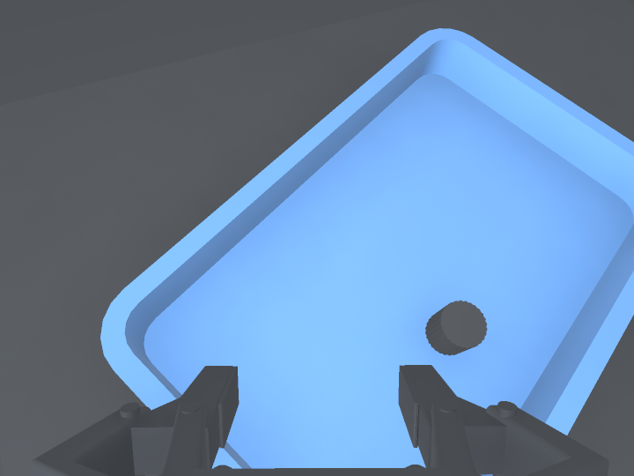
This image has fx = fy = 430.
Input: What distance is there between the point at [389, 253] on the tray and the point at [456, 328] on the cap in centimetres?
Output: Around 4.4 centimetres.
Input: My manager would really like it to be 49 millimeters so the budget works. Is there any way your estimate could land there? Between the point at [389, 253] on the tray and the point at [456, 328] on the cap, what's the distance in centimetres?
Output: Around 4.4 centimetres.
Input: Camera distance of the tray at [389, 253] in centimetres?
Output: Around 18.5 centimetres.
